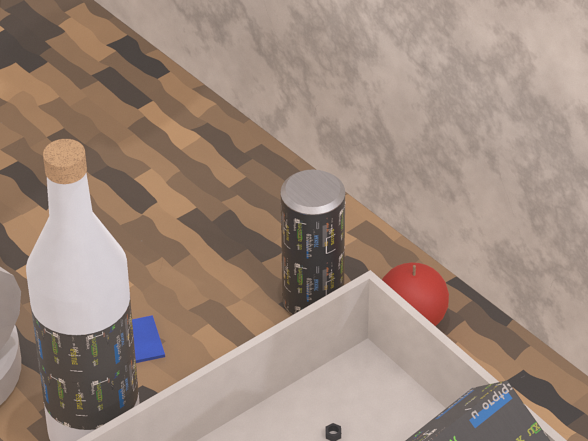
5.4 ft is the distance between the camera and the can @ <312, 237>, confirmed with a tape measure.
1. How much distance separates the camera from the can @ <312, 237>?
5.4 ft, as you mentioned.
